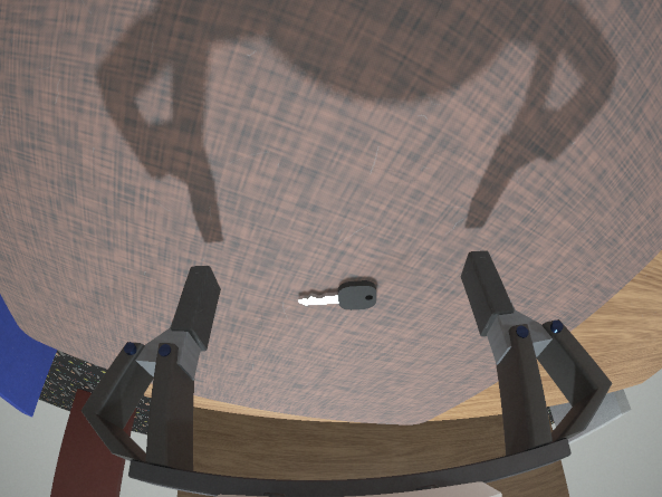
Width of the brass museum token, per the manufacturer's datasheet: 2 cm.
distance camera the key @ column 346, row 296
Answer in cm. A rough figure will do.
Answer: 16 cm.
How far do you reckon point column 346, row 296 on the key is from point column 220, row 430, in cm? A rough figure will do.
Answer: 53 cm.
